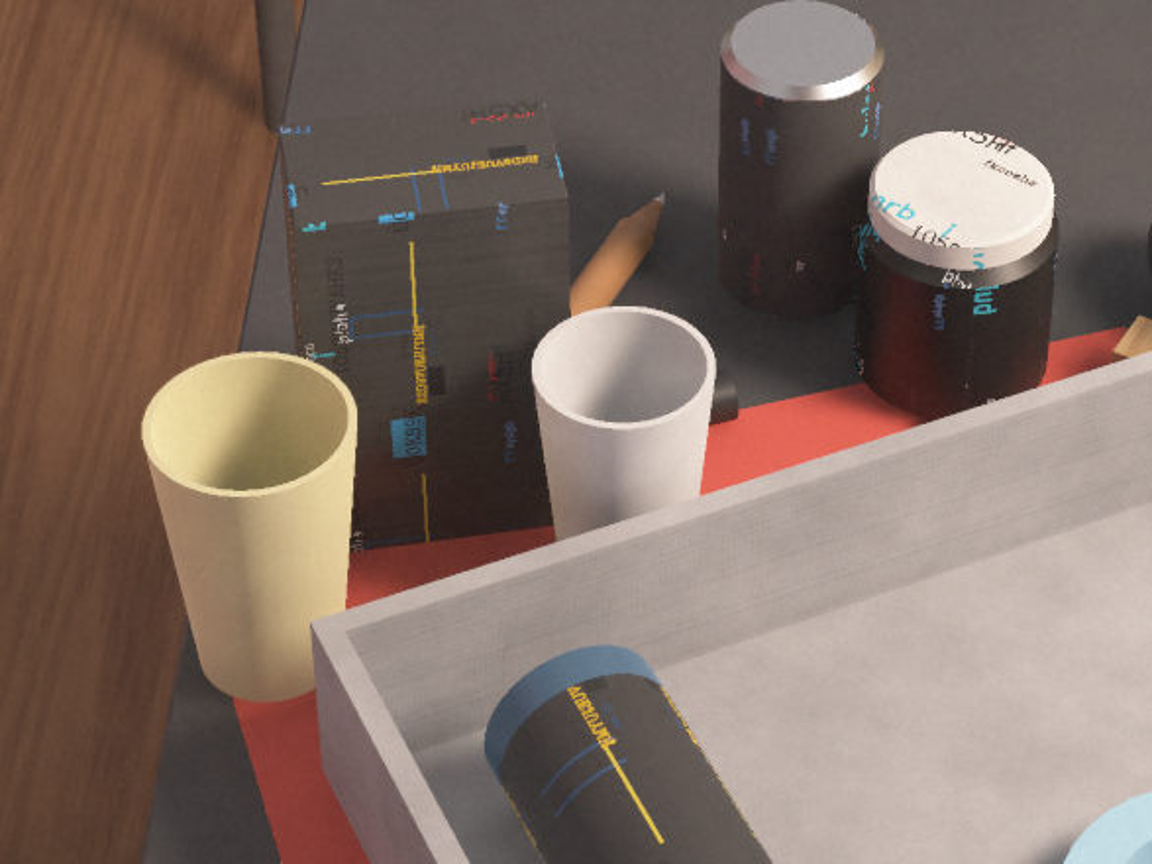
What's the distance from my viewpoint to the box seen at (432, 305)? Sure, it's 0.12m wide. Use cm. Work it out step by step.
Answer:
Physical size: about 12.0 cm (as stated)
Endpoints: (294, 340), (569, 310)
Apparent size = sqrt((569 - 294)^2 + (340 - 310)^2) = 277 px
Focal length: about 3570 px
Depth = focal length * physical size / apparent size = 3570 * 12.0 / 277 = 154.7 cm
